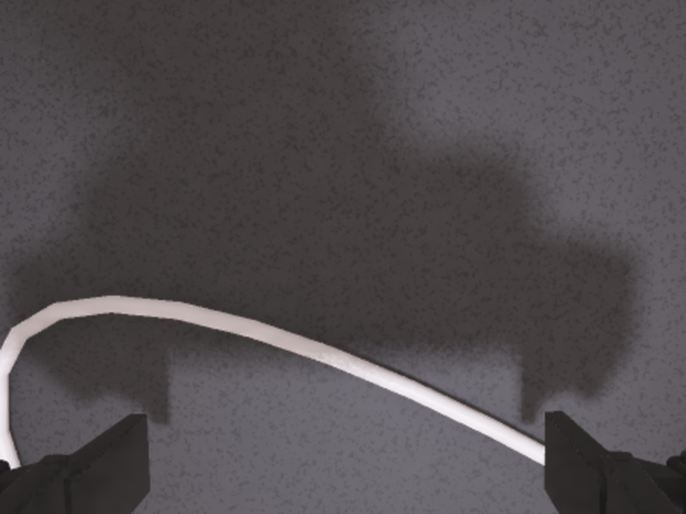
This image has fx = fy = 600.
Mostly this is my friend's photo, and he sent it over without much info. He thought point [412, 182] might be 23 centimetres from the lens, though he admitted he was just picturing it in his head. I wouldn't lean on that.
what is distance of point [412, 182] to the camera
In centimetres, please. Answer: 18.3
